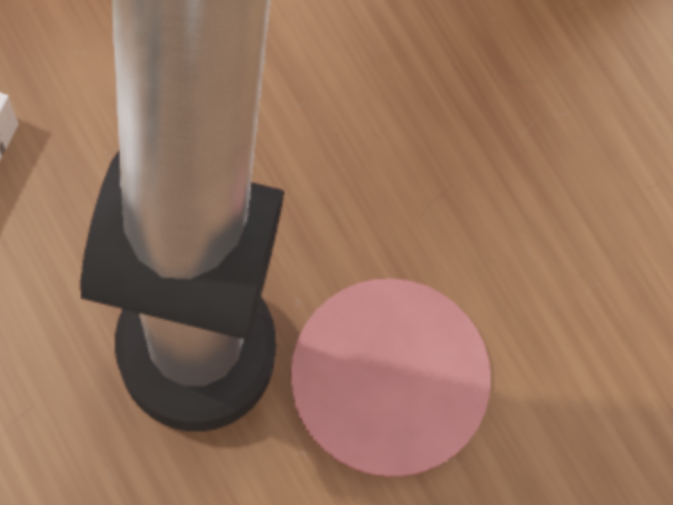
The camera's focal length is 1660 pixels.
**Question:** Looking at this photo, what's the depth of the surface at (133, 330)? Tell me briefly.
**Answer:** Seen from the camera, the surface at (133, 330) lies at a depth of 0.711 m.

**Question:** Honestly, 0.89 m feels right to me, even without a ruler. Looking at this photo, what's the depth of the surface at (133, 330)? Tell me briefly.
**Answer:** The z-distance from the camera to the surface at (133, 330) is 0.711 m.

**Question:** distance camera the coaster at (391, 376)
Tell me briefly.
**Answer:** In camera coordinates, the coaster at (391, 376) has a depth of 0.744 m.

